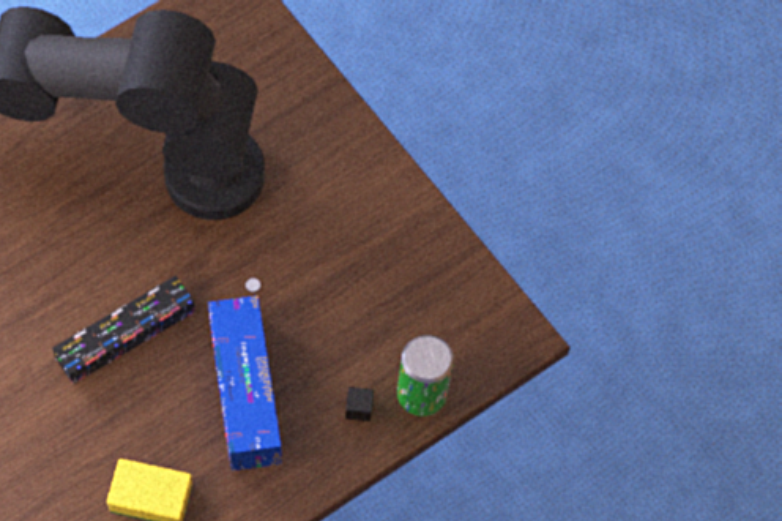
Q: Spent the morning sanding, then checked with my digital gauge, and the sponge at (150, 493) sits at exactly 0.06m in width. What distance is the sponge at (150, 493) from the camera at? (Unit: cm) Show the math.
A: Real size = 6.0 cm (your figure)
Edges: (144, 518), (156, 466)
Size in pixels = sqrt((156 - 144)**2 + (518 - 466)**2) = 53 px
Focal length ~ 1840 px
Depth = focal length * real size / size in pixels = 1840 * 6.0 / 53 = 208.3 cm
